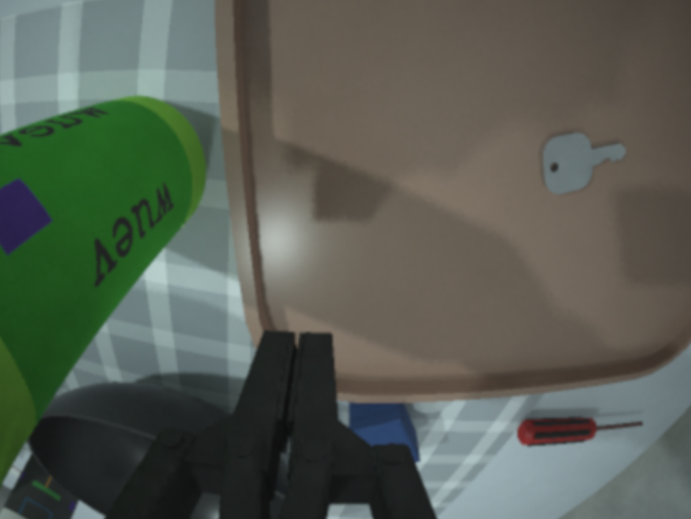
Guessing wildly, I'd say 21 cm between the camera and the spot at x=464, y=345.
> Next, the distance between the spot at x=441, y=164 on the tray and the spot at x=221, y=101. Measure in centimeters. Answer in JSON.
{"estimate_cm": 7.8}
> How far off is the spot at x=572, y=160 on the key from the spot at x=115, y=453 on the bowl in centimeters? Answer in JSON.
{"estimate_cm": 32.3}
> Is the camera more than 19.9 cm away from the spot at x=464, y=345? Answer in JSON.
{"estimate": false}
